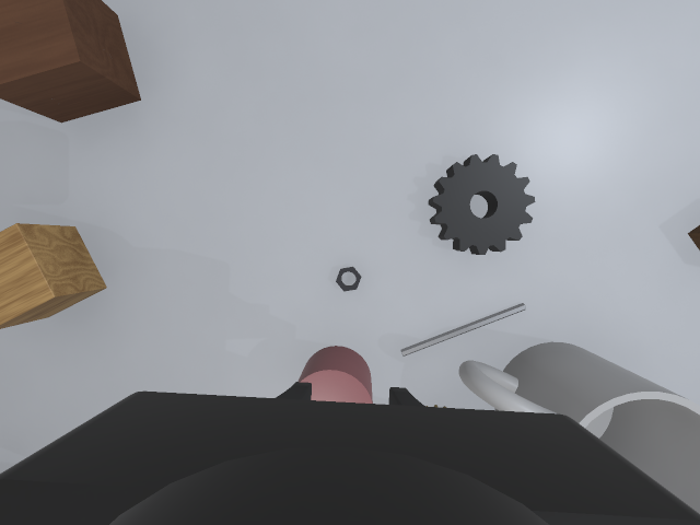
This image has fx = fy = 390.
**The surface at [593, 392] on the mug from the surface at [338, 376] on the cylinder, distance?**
About 109 mm, straight-line.

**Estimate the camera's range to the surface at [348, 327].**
I'd estimate 232 mm.

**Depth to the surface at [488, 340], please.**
Maybe 229 mm.

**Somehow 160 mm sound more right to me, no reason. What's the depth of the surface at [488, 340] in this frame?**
I'd say 229 mm.

